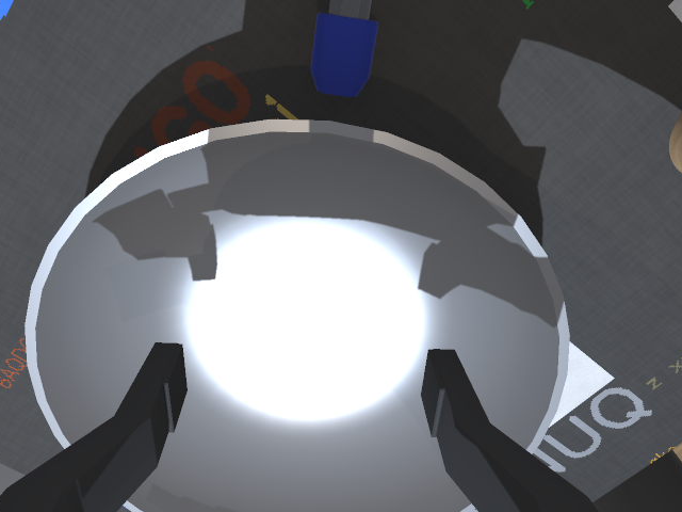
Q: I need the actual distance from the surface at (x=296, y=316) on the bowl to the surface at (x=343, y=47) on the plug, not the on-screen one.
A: around 0.098 m
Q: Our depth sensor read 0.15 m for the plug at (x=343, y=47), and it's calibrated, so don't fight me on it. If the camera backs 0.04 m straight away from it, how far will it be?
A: 0.19 m
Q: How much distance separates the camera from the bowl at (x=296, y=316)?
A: around 0.198 m
